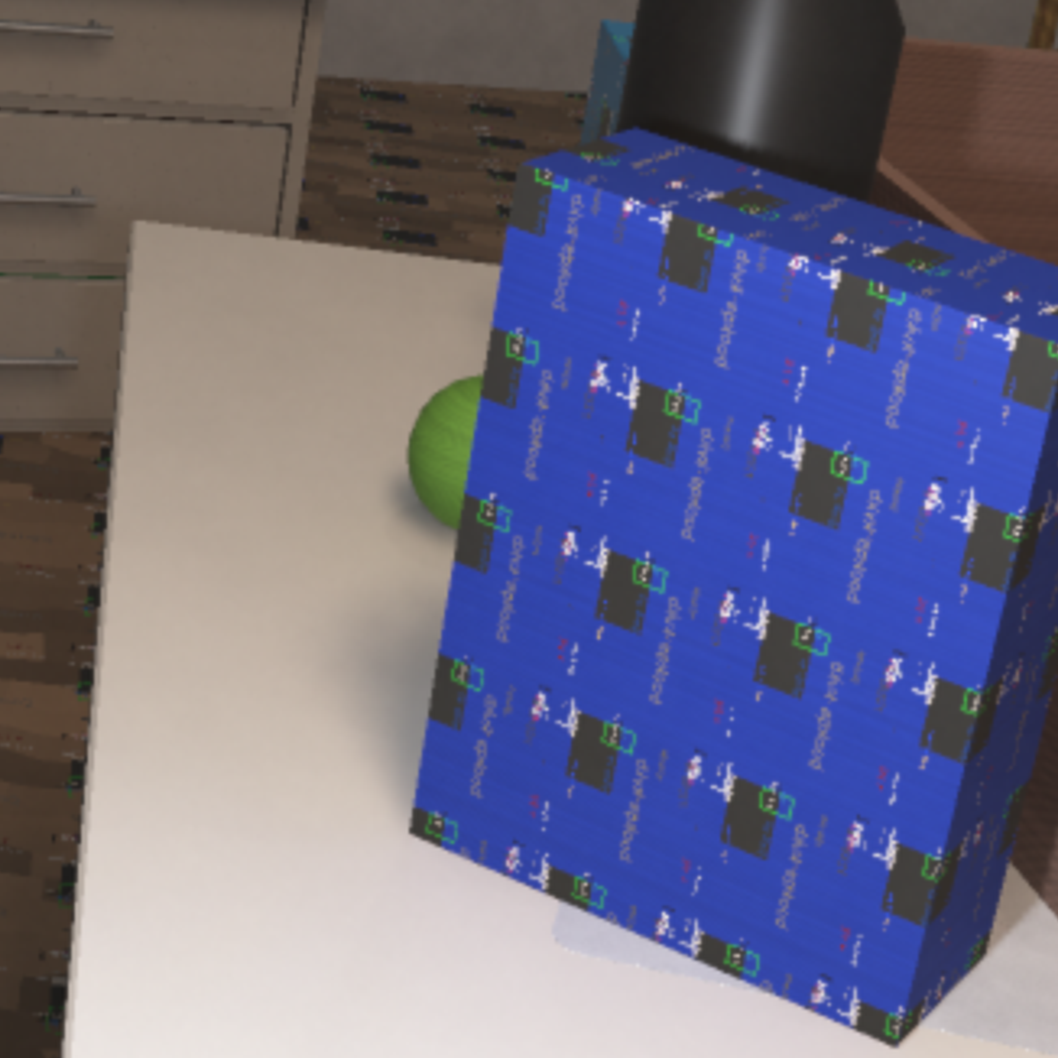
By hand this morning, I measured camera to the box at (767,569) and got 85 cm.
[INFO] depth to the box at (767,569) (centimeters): 85
